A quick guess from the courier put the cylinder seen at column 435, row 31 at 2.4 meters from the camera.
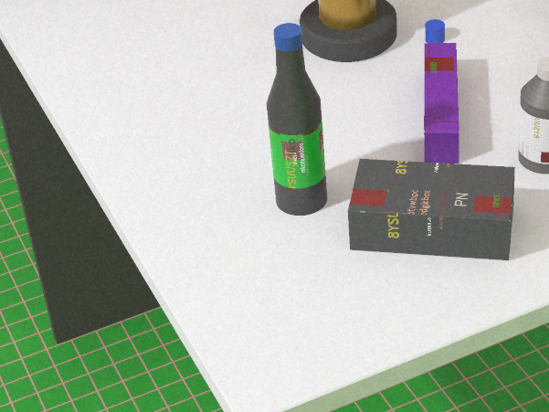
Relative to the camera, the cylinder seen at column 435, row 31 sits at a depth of 1.85 meters.
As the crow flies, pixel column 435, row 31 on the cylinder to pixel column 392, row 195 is 0.39 meters.
